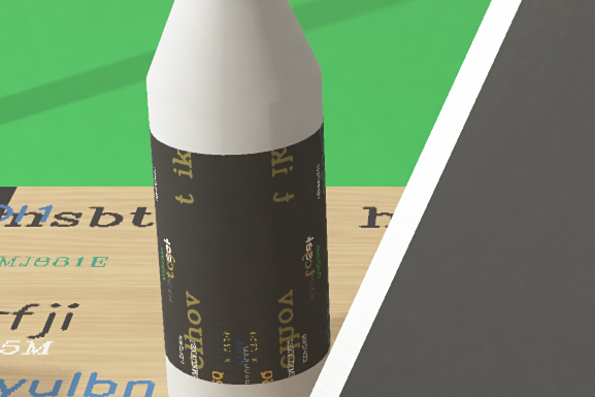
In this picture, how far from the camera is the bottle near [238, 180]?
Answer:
54.2 cm.
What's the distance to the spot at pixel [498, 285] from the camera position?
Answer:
41.1 cm.
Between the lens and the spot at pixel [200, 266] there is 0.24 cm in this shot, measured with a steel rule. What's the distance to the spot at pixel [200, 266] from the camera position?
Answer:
That 0.24 cm doesn't fit this picture. I'd estimate 55.6 cm.
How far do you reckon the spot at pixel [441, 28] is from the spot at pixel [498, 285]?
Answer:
236.9 cm.
